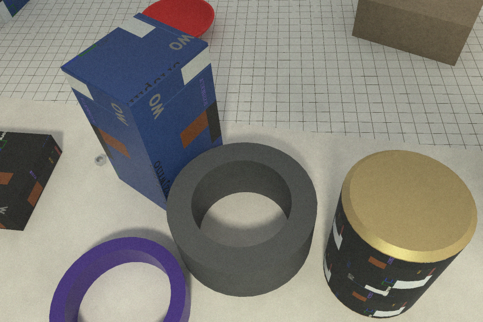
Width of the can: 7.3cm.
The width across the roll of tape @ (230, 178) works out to 11.1cm.
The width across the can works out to 7.3cm.
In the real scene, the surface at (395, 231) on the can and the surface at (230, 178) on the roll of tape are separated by 16.1cm, point to point.
